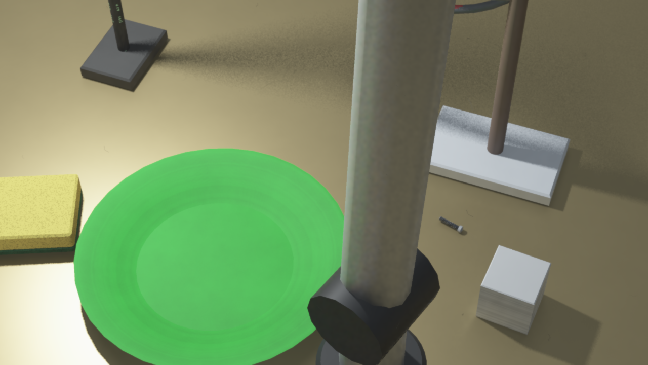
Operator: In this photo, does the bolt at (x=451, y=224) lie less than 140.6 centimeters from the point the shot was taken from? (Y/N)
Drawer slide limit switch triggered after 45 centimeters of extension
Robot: Y
